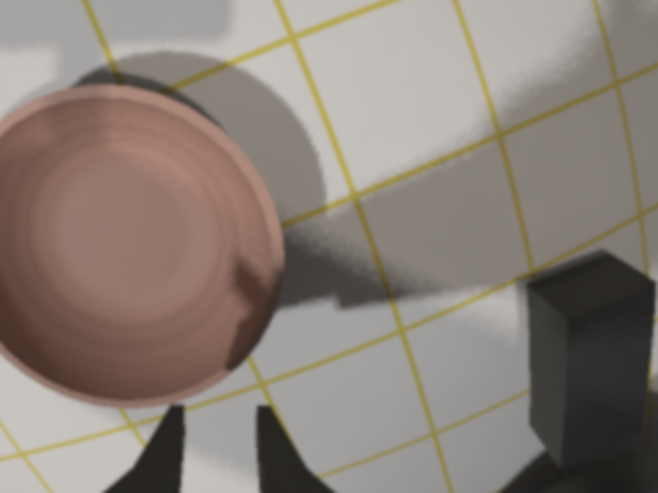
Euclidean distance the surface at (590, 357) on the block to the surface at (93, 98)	17.2 centimetres
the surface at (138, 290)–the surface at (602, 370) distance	15.9 centimetres
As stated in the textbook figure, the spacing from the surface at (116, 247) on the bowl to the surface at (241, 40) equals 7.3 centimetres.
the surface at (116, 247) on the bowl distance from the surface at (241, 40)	7.3 centimetres
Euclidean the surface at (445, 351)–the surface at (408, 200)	5.9 centimetres
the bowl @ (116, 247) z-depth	16 centimetres
